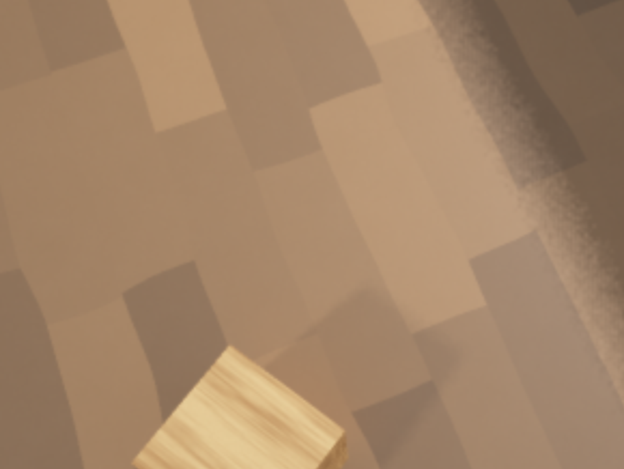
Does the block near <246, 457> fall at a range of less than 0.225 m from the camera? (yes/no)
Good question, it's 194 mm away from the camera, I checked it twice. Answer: yes
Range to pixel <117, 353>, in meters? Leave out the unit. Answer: 0.233
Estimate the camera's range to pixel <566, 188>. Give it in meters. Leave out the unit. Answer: 0.243
